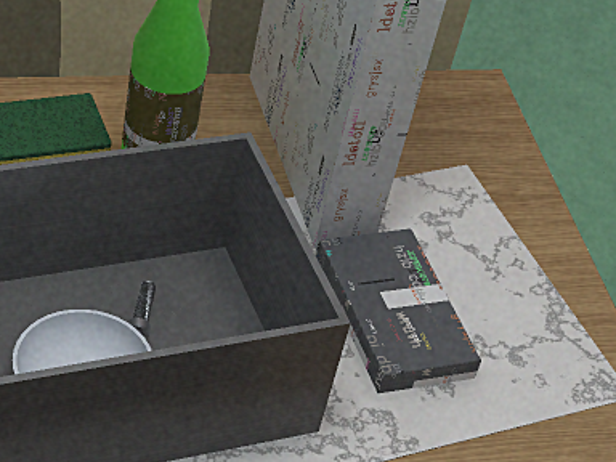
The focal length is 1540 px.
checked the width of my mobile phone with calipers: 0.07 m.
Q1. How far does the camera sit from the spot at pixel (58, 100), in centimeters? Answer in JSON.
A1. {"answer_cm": 129.6}

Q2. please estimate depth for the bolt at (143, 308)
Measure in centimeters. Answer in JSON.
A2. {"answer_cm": 116.6}

